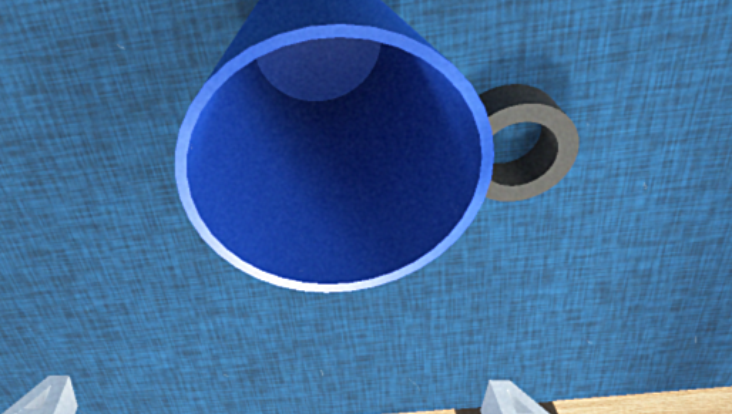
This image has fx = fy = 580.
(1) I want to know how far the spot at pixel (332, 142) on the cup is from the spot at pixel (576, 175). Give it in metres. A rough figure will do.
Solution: 0.13 meters
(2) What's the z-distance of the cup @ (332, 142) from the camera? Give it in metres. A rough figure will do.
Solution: 0.22 meters
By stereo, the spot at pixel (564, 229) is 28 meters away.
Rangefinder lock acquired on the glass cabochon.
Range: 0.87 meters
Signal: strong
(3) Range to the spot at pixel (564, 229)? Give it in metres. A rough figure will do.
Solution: About 0.31 meters, going by the photo. Is 28 meters a typo?
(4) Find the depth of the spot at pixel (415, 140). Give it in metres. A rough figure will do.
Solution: 0.2 meters
